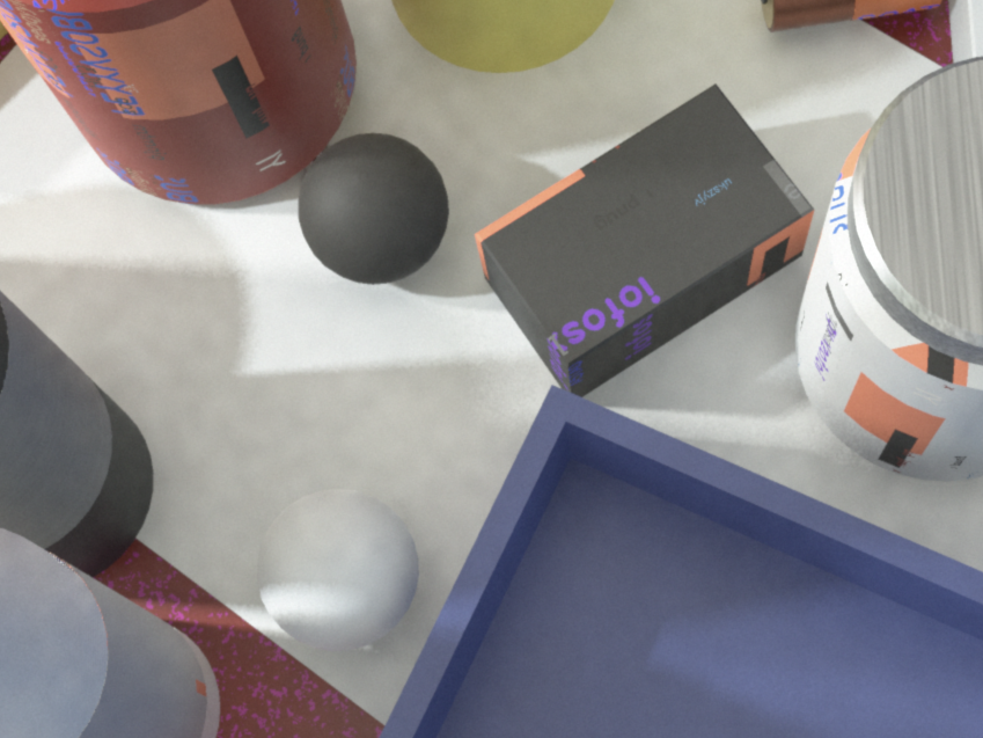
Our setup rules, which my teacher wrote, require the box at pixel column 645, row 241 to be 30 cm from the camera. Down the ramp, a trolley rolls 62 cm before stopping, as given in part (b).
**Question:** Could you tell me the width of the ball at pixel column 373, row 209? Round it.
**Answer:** 4 cm

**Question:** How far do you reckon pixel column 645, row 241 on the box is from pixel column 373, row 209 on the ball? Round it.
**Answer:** 7 cm

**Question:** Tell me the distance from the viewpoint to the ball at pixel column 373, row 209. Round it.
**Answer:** 44 cm

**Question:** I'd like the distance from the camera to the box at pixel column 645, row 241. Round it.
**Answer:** 44 cm

